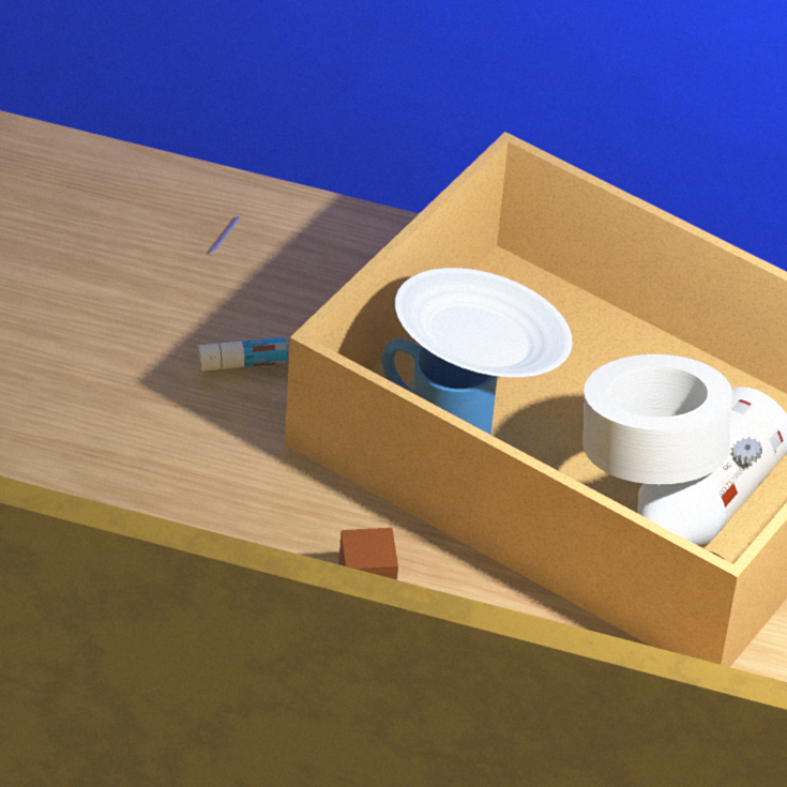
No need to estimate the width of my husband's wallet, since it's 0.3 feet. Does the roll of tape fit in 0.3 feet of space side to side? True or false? false
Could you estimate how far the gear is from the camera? about 9 feet
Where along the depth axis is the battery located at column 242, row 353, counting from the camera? about 9.4 feet
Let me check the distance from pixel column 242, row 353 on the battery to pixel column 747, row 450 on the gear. about 1.4 feet
